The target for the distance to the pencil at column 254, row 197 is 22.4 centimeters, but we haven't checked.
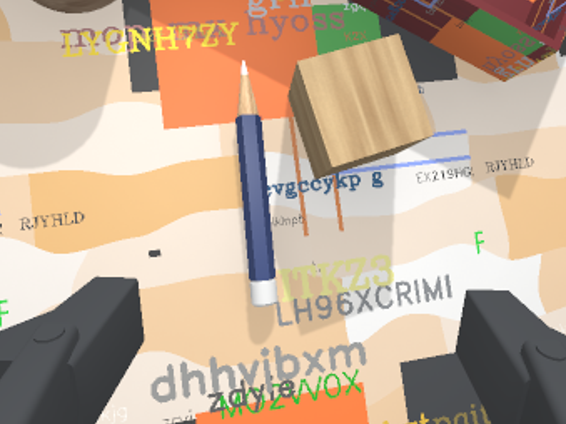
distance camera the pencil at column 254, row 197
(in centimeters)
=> 15.5 cm.
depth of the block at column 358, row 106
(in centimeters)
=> 13.2 cm.
